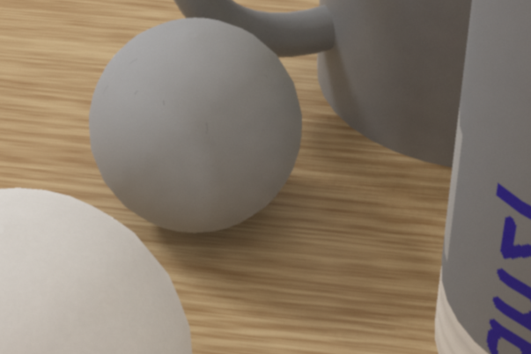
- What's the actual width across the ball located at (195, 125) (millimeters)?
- 41 millimetres
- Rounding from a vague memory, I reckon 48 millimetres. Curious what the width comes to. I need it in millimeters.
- 41 millimetres
